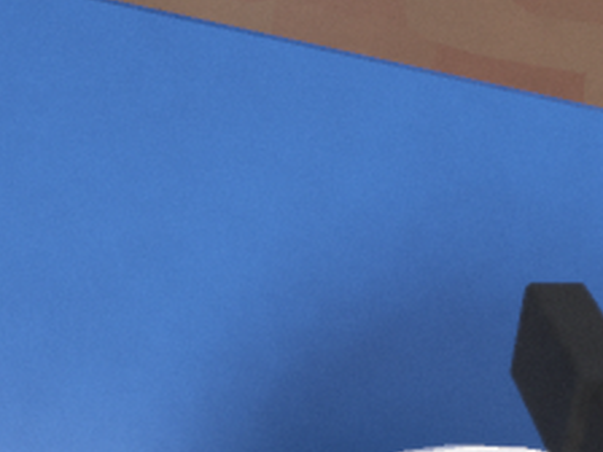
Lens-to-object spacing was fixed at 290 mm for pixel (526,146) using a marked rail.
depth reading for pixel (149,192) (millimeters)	272
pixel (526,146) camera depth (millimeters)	290
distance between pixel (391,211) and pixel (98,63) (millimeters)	86
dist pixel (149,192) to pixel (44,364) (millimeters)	51
